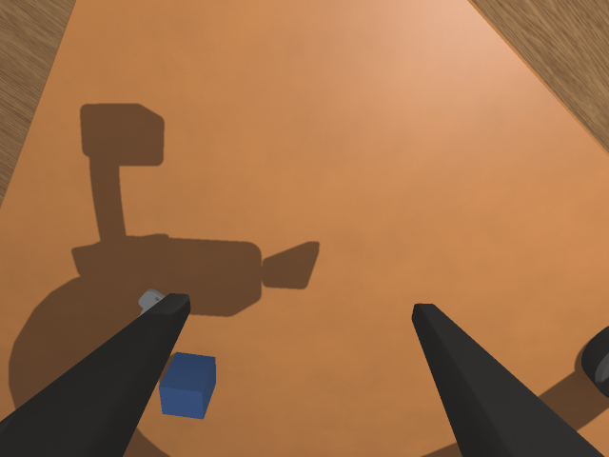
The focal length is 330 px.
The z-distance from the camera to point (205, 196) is 9.7 inches.
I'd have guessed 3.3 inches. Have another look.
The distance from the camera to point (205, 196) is 9.7 inches.
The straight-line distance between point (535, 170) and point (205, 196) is 9 inches.
